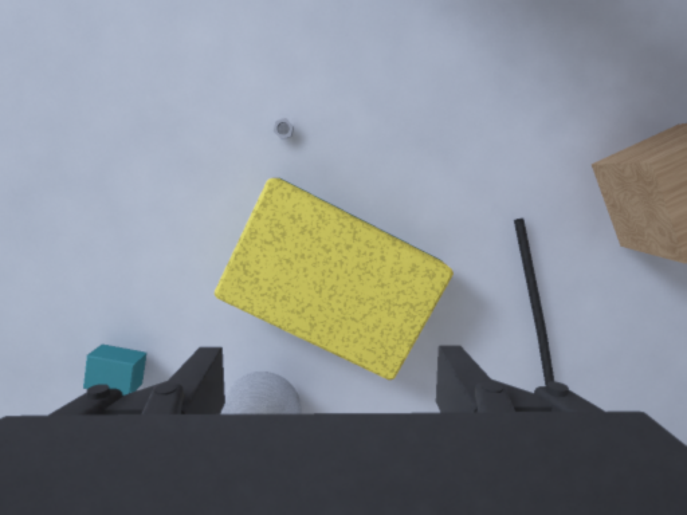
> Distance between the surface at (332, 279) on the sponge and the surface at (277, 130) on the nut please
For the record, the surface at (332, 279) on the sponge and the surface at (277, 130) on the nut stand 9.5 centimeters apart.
9.5 centimeters
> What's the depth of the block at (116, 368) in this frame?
29 centimeters
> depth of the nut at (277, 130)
28 centimeters
